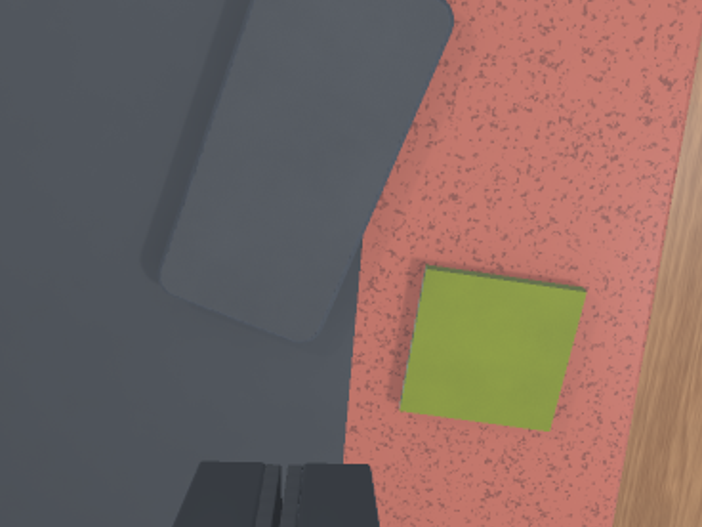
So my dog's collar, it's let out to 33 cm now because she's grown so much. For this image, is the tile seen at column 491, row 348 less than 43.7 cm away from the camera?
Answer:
Yep
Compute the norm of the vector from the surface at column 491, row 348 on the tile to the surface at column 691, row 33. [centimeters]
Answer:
About 14.8 cm
